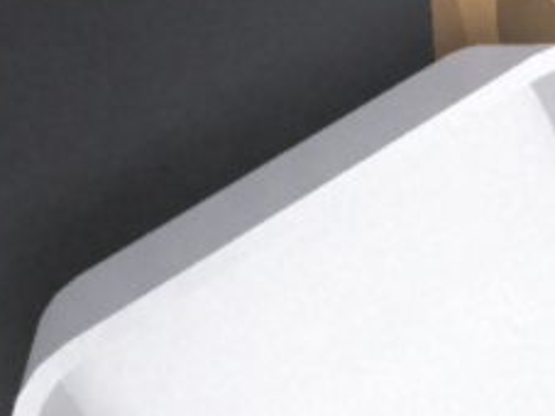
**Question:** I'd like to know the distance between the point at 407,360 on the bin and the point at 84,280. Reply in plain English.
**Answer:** Straight-line distance, the point at 407,360 on the bin to the point at 84,280: 10.9 centimetres.

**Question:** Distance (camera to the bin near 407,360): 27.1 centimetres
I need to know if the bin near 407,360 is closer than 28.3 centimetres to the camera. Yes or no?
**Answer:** yes

